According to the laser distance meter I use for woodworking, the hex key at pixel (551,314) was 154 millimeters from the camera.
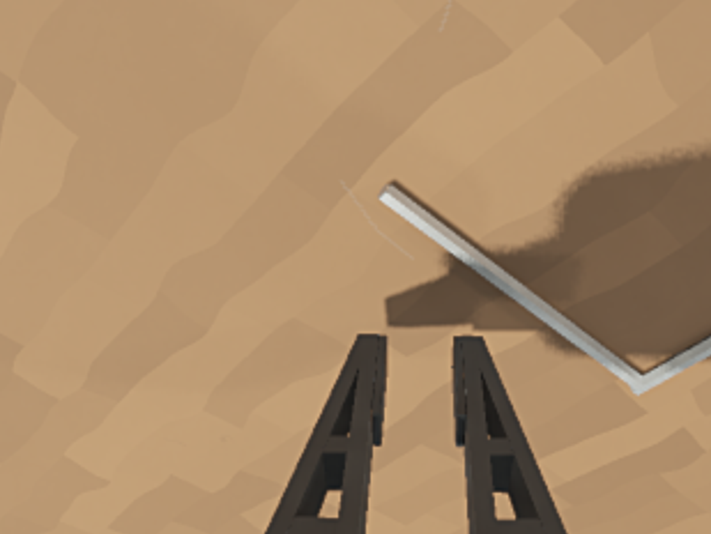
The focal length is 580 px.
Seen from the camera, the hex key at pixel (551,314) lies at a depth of 154 millimeters.
